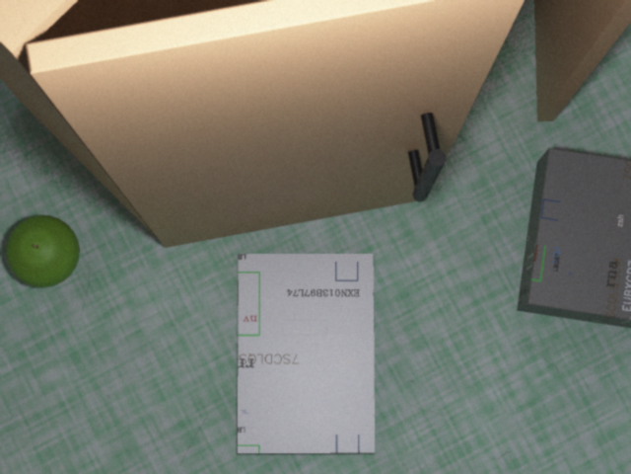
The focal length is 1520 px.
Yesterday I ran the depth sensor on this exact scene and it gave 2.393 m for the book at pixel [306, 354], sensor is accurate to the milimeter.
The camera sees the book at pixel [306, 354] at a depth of 2.393 m.
